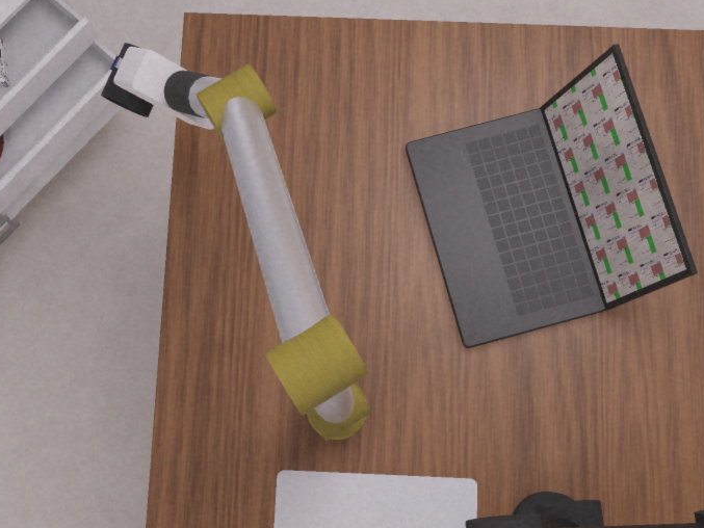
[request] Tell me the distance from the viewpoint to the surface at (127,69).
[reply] ~1174 mm
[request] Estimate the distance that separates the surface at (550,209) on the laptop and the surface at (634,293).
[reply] ~177 mm
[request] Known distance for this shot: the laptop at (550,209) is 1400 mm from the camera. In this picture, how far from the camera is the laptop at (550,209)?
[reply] 1400 mm
